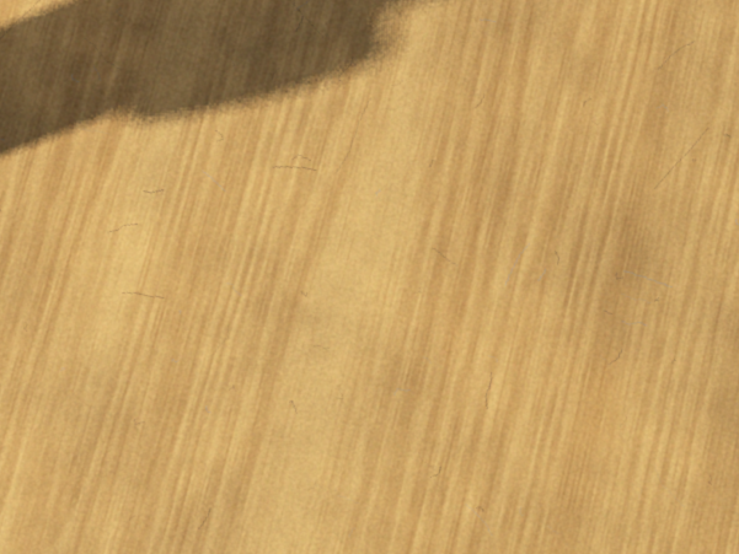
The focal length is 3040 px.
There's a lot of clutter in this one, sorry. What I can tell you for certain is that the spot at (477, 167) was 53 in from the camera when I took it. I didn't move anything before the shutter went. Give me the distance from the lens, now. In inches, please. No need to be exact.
53 in
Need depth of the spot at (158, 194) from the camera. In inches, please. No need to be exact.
53 in
